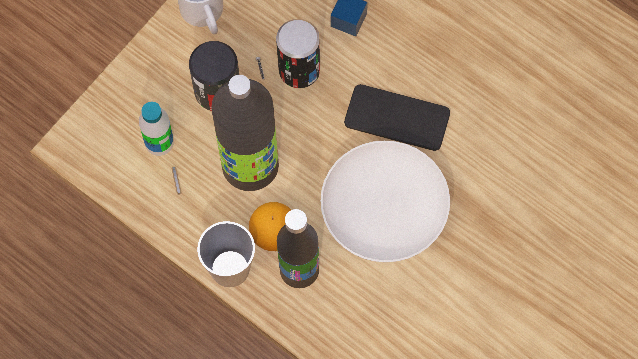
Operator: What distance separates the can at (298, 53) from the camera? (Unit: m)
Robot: ~2.62 m
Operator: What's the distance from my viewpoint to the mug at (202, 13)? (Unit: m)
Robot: ~2.73 m
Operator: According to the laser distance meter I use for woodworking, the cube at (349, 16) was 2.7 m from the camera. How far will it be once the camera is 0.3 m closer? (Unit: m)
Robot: 2.4 m
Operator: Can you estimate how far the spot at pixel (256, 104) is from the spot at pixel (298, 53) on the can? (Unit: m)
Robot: ~0.21 m
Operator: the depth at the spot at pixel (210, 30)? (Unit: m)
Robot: ~2.72 m
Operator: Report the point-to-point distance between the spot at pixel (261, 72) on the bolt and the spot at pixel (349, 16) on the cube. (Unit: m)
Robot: ~0.16 m
